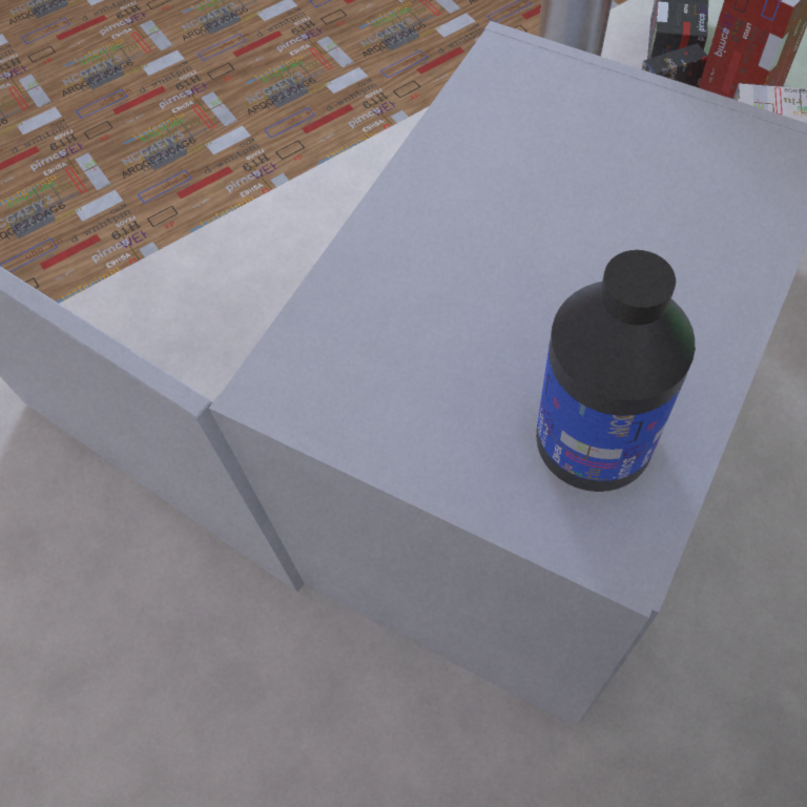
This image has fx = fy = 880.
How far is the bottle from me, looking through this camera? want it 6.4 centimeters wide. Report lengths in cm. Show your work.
Actual span: about 6.3 cm
Opposite edges: (549, 343), (676, 395)
Span in pixels = sqrt((676 - 549)^2 + (395 - 343)^2) = 137 px
Distance from the camera = focal length * actual span / span in pixels = 880 * 6.3 / 137 = 40.5 cm
